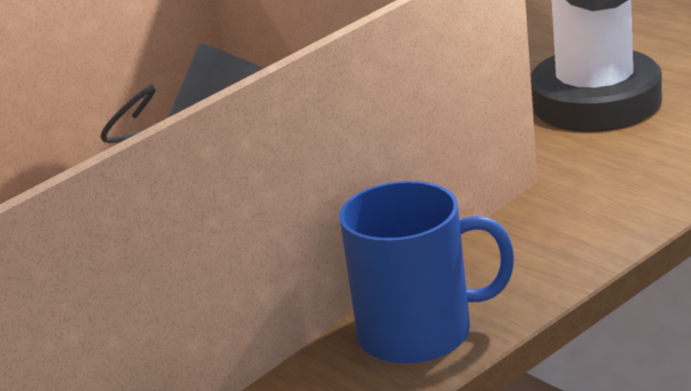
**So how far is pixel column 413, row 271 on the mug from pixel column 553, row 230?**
0.22 meters.

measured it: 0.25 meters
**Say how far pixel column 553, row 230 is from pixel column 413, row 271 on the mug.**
0.25 meters.

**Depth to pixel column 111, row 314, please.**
1.02 meters.

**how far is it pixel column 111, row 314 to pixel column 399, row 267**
0.24 meters.

